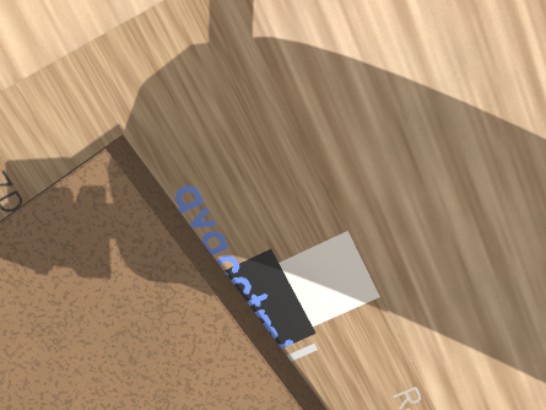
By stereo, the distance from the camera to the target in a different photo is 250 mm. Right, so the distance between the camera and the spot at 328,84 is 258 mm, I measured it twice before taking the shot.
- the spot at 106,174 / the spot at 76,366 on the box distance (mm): 89
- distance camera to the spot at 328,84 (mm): 258
